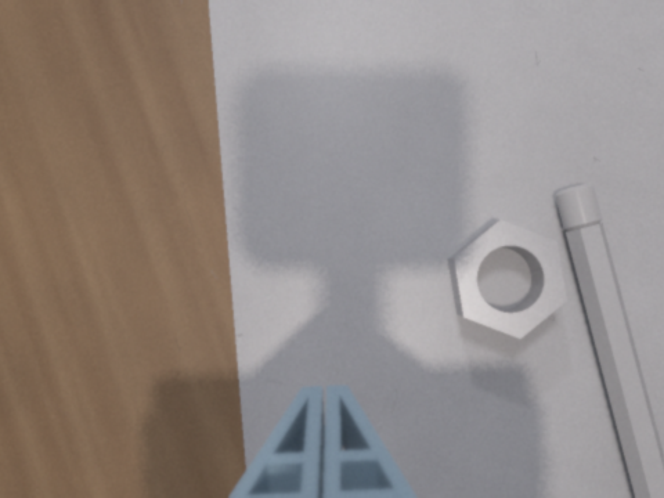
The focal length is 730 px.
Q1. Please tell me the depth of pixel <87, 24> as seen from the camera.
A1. Approx. 198 mm.

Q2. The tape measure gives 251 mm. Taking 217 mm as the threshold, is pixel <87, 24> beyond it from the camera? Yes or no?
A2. Yes.

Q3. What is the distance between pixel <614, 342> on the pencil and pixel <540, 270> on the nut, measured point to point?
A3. Approx. 33 mm.

